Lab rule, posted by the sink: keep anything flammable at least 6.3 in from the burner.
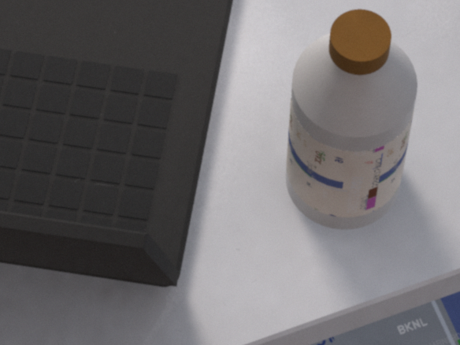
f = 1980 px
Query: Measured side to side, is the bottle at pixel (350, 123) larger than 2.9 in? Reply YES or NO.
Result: NO.
